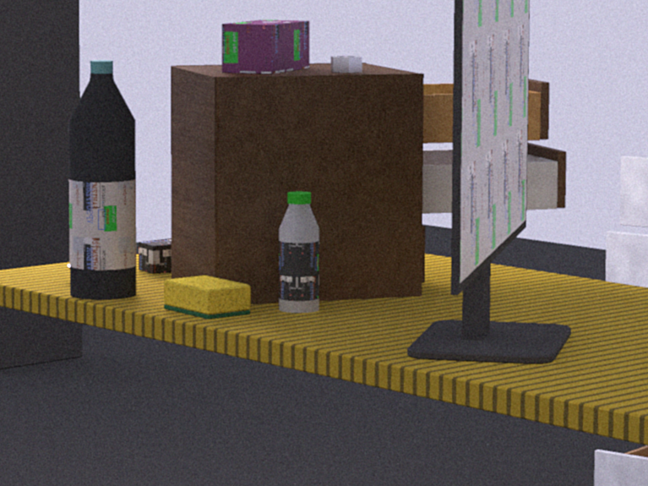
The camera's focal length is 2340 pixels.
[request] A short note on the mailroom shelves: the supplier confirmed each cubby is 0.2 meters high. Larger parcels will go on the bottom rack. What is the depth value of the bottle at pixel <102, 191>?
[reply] 3.1 meters.
